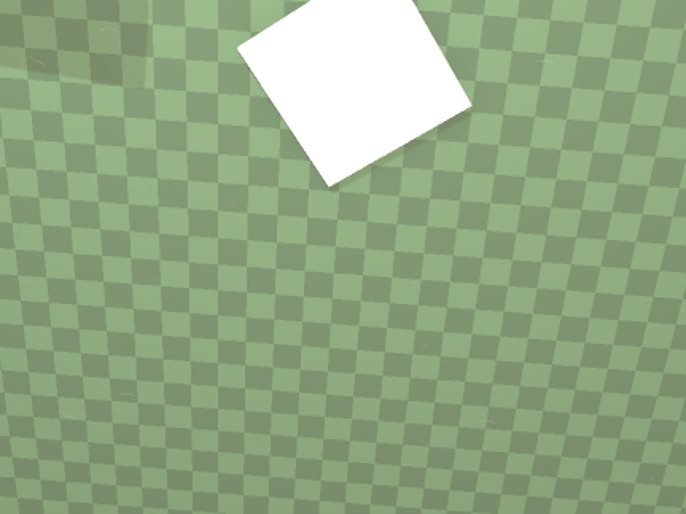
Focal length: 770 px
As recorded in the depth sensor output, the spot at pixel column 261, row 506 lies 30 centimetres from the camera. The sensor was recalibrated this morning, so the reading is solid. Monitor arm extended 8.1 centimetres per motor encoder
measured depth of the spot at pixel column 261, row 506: 30 centimetres
